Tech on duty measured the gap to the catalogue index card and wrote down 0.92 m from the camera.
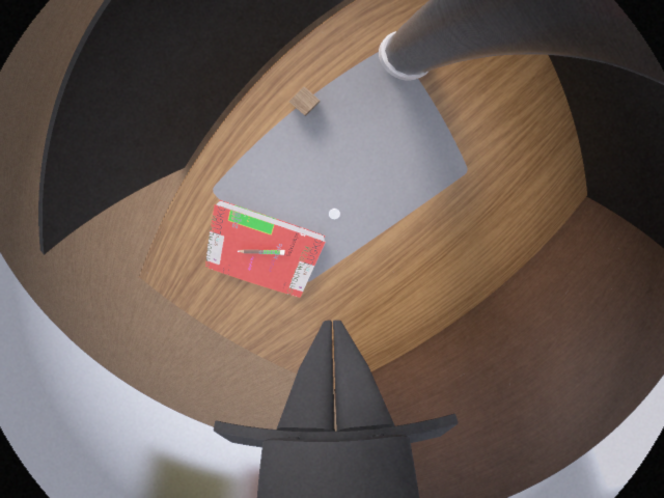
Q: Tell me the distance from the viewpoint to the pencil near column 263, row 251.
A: 0.42 m
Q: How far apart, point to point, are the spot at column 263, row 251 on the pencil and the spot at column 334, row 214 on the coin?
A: 0.15 m
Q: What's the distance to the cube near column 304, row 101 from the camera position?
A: 0.3 m
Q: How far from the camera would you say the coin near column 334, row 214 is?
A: 0.43 m
